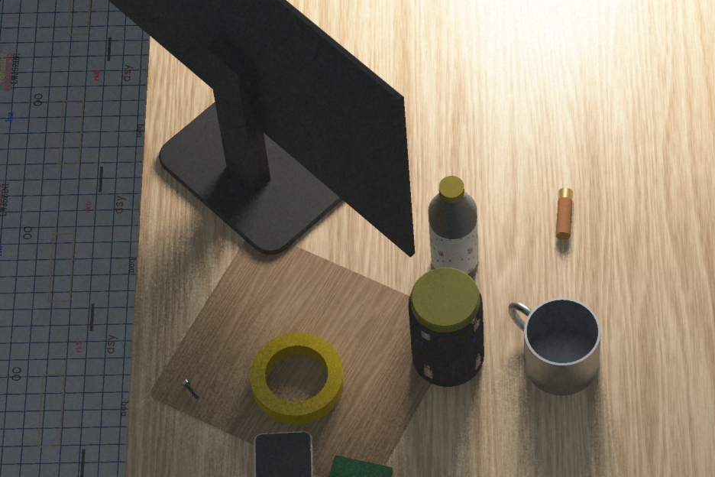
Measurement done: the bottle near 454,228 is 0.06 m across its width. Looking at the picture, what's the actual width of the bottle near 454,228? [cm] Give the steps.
Actual size = 6.0 cm (as stated)
No estimate is needed, so the answer is 6.0 cm.
